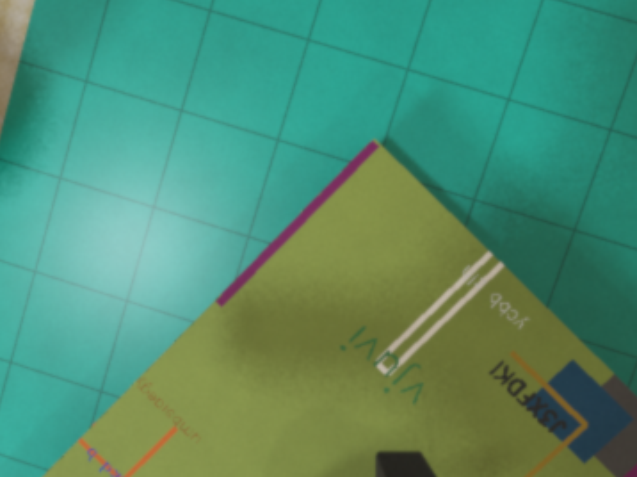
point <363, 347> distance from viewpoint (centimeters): 20.8
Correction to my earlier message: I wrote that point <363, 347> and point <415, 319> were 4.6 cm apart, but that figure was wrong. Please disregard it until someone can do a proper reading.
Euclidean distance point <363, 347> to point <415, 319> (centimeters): 1.8
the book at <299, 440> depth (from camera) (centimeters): 21
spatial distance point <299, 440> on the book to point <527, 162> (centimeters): 11.1
